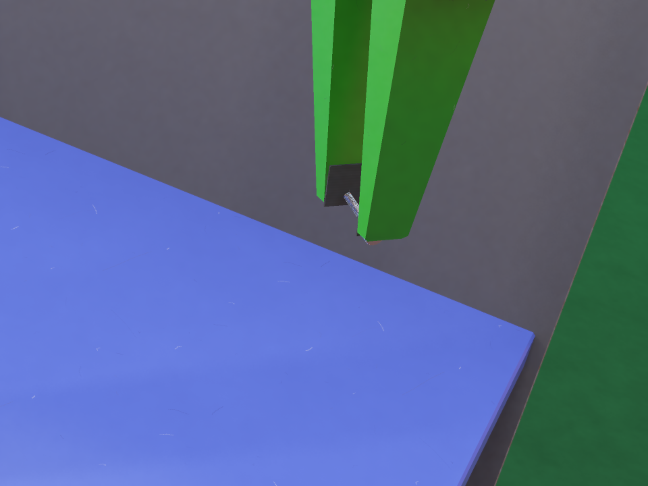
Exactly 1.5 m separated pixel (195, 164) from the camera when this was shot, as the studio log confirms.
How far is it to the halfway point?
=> Going by the figure you gave, it's 0.75 m.
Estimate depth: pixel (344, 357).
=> 1.38 m from the camera.
